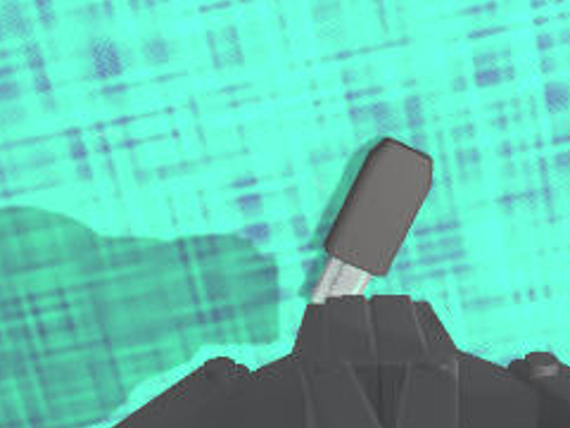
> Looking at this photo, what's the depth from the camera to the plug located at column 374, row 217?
approximately 8 in
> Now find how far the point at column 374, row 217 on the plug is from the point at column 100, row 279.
approximately 3.2 in
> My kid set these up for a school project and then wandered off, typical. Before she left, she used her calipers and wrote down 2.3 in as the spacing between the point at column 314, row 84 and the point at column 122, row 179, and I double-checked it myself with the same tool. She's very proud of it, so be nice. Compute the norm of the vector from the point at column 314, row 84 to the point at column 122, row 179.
2.3 in
